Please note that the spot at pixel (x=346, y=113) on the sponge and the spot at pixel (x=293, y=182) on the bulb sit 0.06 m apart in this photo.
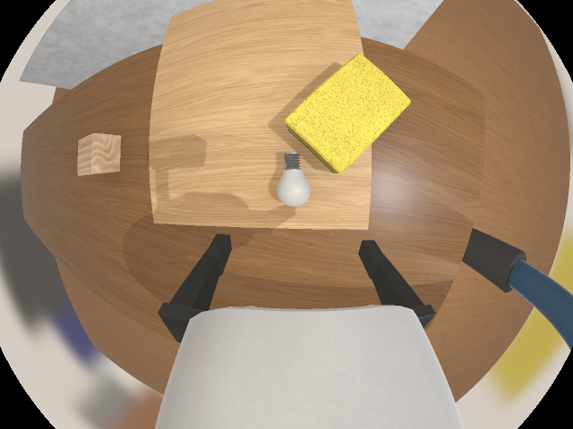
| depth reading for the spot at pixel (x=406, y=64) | 0.12 m |
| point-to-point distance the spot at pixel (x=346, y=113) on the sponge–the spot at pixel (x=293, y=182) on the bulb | 0.06 m |
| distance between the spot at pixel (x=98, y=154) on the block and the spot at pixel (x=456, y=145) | 0.36 m |
